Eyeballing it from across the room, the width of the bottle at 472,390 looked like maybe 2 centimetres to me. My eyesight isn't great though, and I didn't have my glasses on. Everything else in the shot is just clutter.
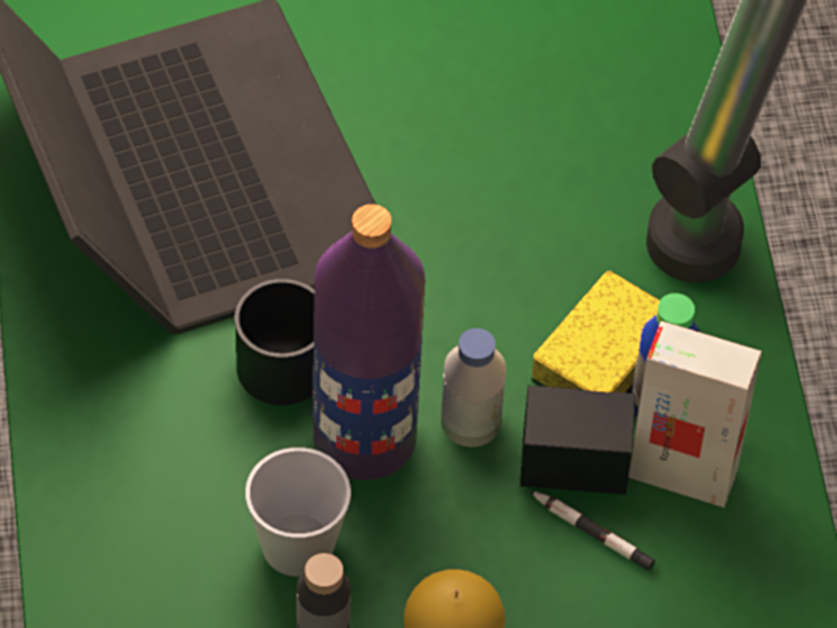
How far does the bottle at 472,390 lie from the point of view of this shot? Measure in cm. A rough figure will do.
Approx. 284 centimetres.

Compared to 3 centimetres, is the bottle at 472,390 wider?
Yes.

